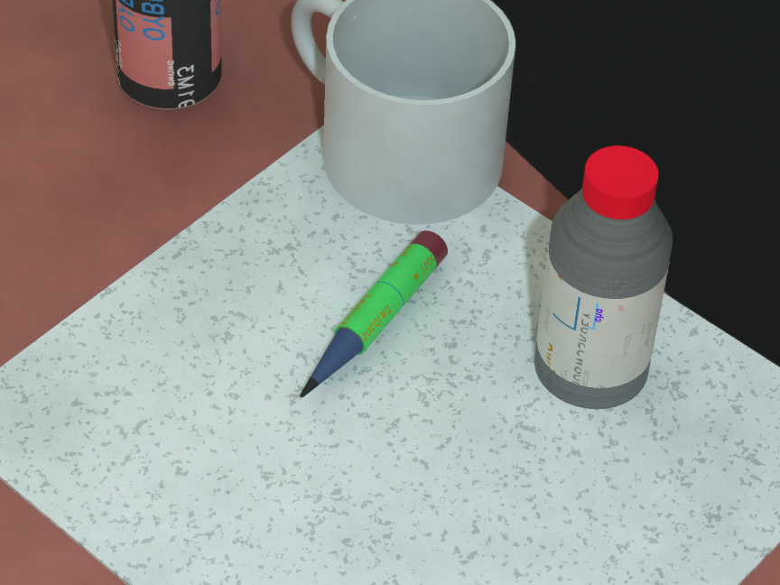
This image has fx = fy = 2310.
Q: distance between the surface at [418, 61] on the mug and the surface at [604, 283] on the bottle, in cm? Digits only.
21.4
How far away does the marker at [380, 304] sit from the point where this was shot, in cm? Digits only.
104.8
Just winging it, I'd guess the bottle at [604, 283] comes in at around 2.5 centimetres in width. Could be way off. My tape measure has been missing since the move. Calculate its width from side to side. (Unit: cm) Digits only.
5
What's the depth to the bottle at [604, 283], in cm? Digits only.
96.6
